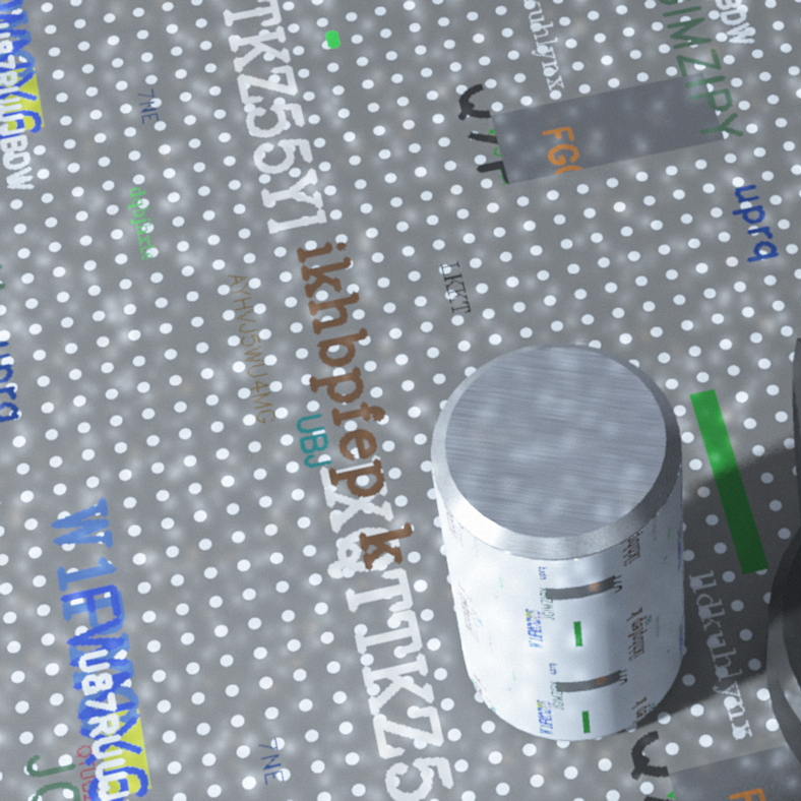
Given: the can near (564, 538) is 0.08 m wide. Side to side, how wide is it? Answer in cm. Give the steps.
Physical size: about 8.0 cm (as stated)
So the width is 8.0 cm.
